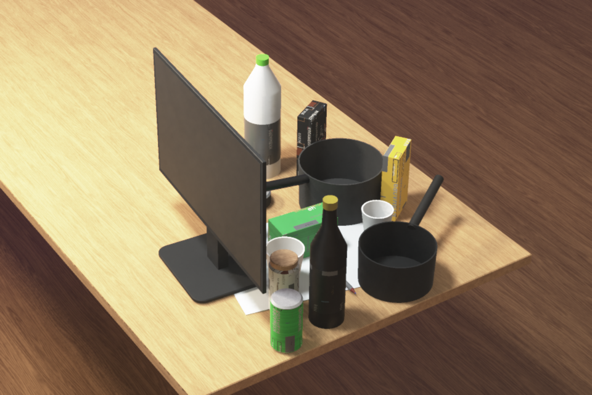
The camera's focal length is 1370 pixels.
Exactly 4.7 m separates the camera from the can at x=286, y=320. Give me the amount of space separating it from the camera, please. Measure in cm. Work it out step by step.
Distance from the camera ≈ 470.0 cm (given)
So the depth is 470.0 cm.
